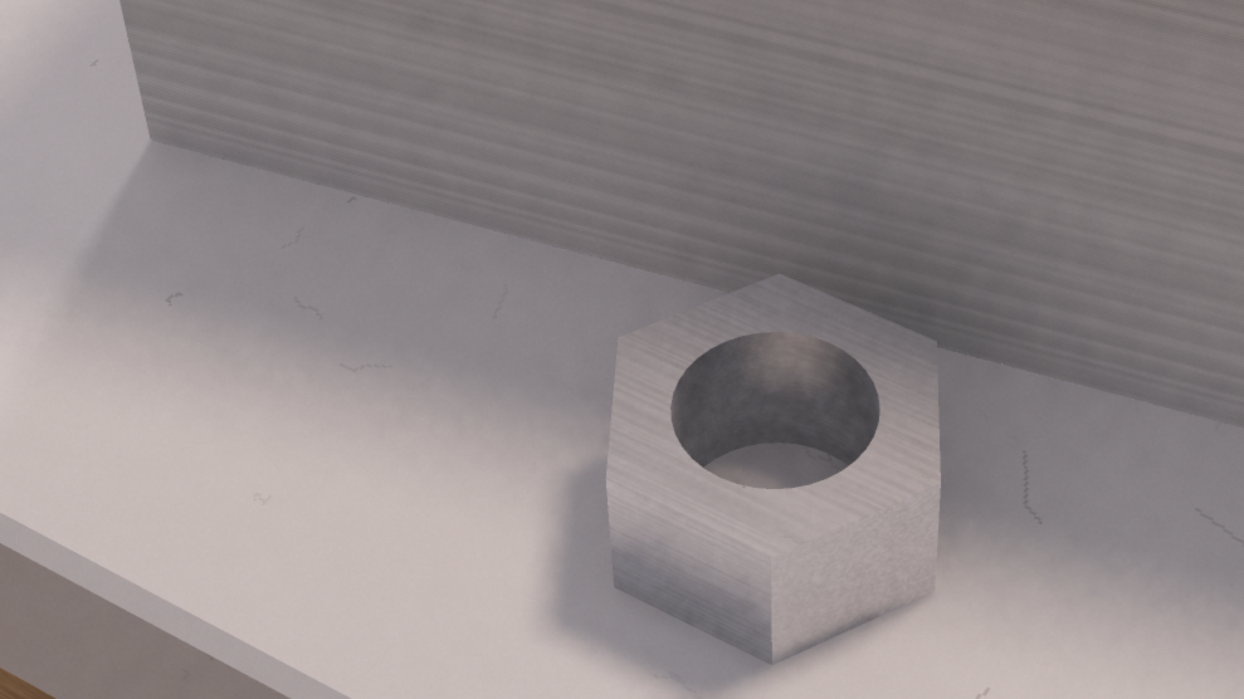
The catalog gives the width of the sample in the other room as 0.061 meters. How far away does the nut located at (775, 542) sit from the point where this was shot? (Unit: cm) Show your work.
Physical span ≈ 3.2 cm
Edge pixels: (606, 469), (940, 469)
Apparent span = 940 − 606 = 334 px
Focal length ≈ 2750 px
Distance from the camera = focal length × physical span ÷ apparent span = 2750 × 3.2 ÷ 334 = 26.3 cm
